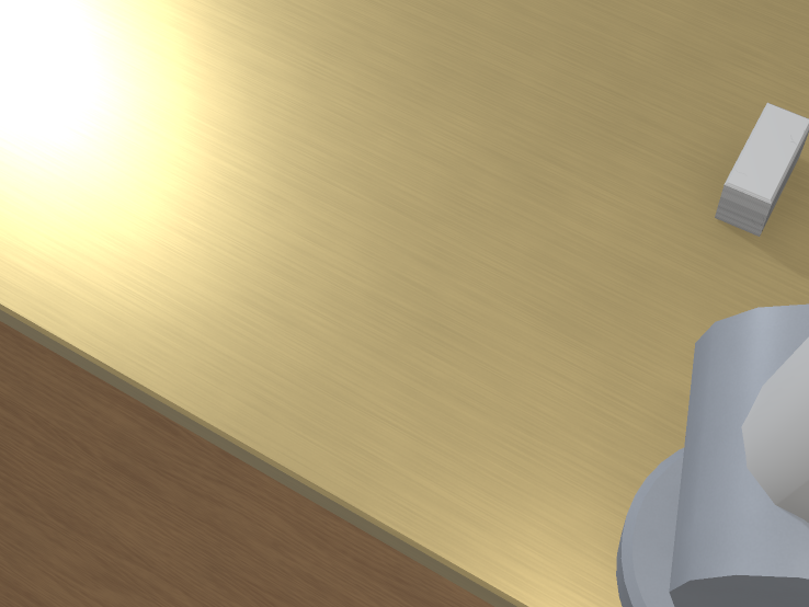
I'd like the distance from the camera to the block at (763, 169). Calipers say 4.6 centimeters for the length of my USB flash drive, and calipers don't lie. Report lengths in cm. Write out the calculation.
Actual size ~ 6.0 cm
Edge pixels: (734, 225), (791, 112)
Size in the image = sqrt((791 - 734)**2 + (225 - 112)**2) = 127 px
Focal length ~ 1140 px
Distance from the camera = focal length * actual size / size in the image = 1140 * 6.0 / 127 = 53.9 cm
